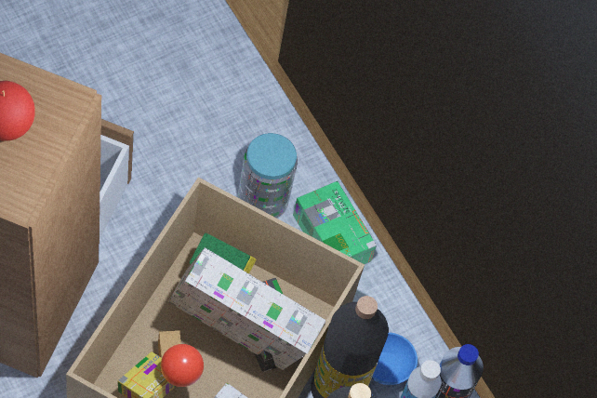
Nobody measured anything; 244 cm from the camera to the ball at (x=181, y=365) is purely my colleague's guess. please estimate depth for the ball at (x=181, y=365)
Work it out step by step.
Real size: about 6.4 cm
Endpoints: (161, 365), (203, 365)
Apparent size = 203 - 161 = 42 px
Focal length: about 1680 px
Distance from the camera = focal length * real size / apparent size = 1680 * 6.4 / 42 = 256.0 cm
